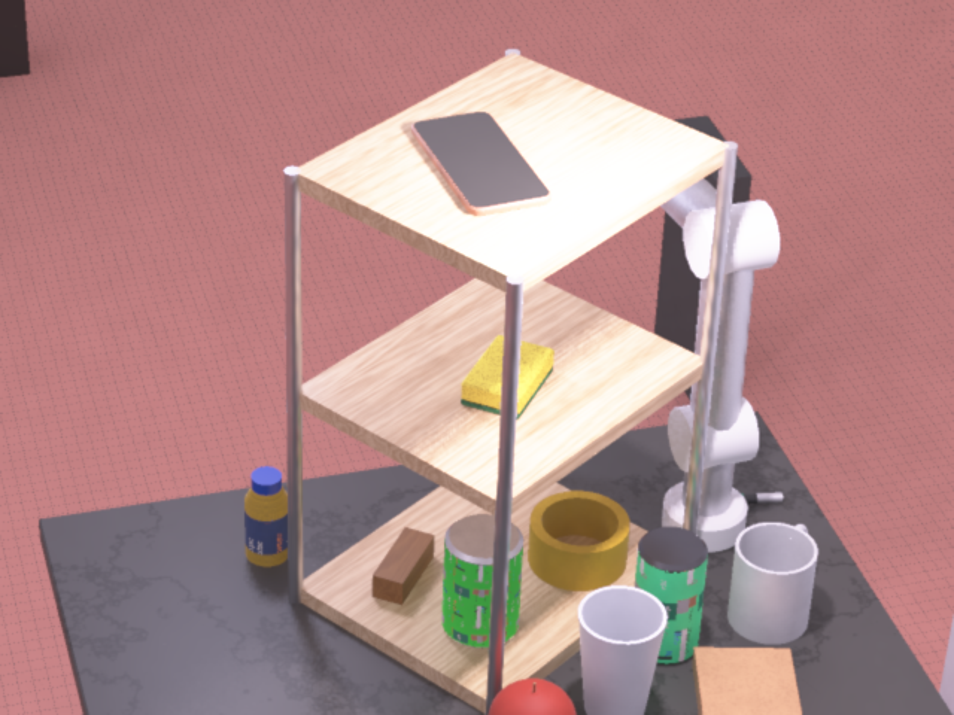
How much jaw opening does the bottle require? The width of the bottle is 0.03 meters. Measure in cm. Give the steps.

Real size = 3.0 cm (from the question)
Answer: 3.0 cm
